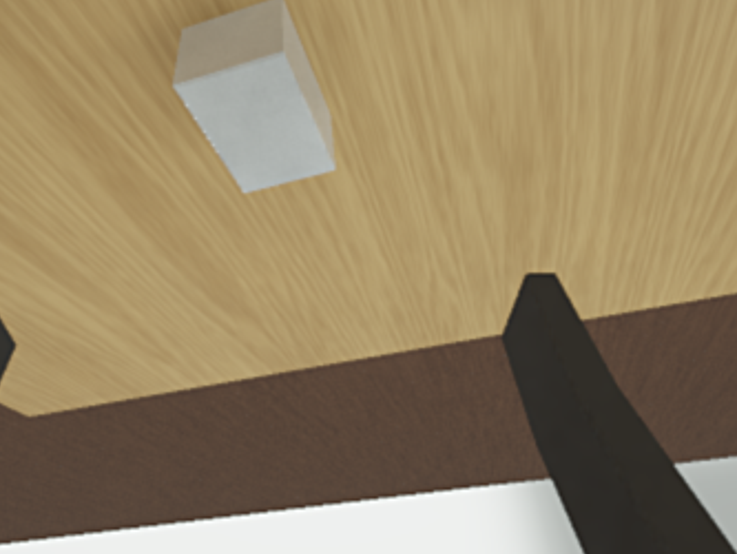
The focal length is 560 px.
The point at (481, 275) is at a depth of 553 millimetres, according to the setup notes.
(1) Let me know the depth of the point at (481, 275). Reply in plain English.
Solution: The camera is 553 millimetres from the point at (481, 275).
